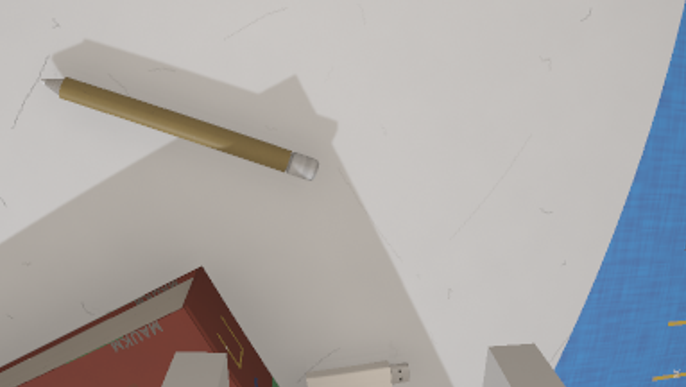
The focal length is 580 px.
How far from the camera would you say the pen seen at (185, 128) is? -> 0.175 m.
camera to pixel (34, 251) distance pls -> 0.188 m.
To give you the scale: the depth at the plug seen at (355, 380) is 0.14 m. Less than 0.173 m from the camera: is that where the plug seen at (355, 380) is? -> Yep.
